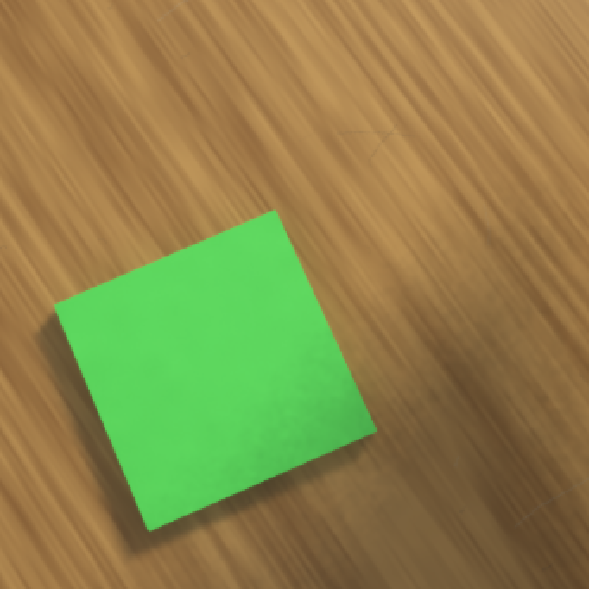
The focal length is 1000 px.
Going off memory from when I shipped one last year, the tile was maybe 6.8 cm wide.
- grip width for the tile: 6.1 cm.
